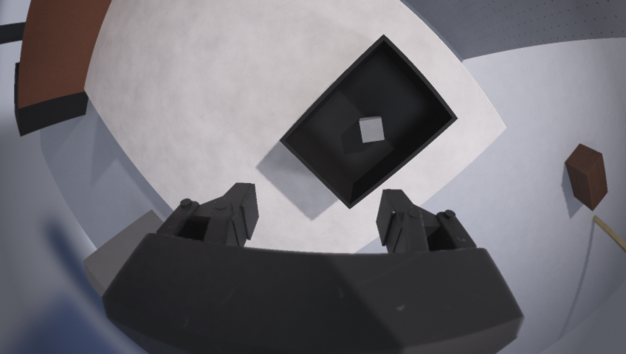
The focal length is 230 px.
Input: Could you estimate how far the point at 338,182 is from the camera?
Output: approximately 14.2 inches
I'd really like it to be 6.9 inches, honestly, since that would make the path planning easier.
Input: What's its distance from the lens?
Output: approximately 14.2 inches
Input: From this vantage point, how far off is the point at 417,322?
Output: approximately 1.1 inches
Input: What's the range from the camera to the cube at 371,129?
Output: approximately 13 inches
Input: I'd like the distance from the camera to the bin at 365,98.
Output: approximately 13.7 inches
